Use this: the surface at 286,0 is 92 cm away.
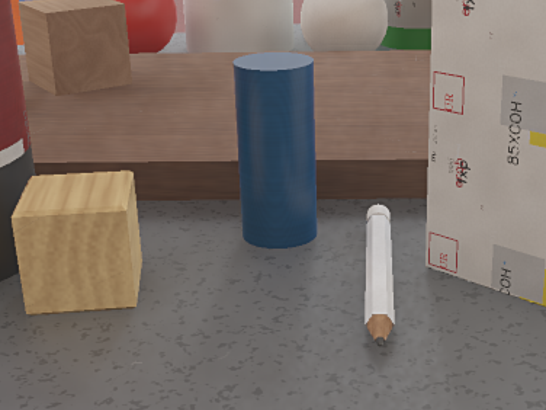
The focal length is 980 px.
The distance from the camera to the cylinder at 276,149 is 48 cm.
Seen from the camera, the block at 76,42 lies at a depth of 71 cm.
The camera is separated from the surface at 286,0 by 92 cm.
